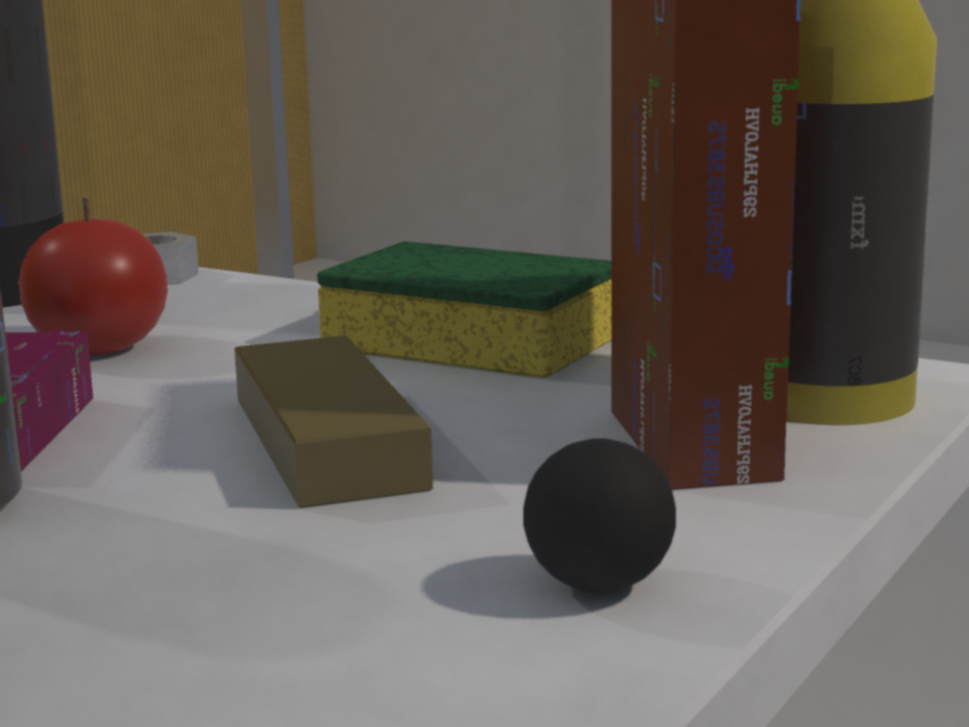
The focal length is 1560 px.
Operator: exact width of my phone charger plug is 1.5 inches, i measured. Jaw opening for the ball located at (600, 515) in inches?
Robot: 1.6
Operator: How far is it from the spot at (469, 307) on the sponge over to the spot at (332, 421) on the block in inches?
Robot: 5.6
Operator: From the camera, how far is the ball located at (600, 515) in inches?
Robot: 16.3
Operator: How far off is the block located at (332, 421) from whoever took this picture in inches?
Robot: 20.3
